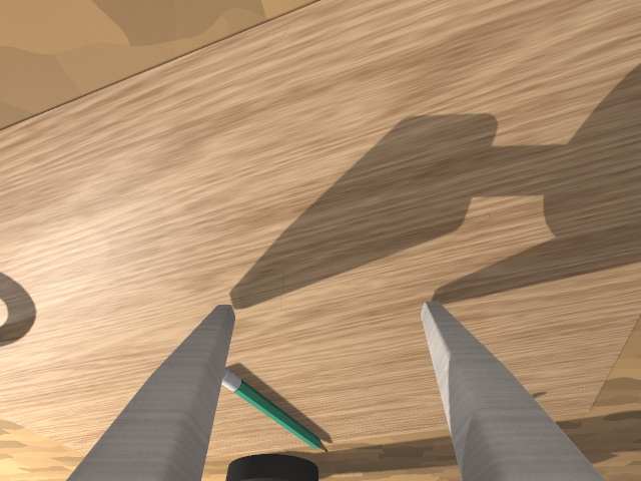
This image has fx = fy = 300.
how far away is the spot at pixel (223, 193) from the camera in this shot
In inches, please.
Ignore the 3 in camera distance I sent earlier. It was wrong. 4 in
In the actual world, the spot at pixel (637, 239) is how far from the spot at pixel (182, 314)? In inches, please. 8 in
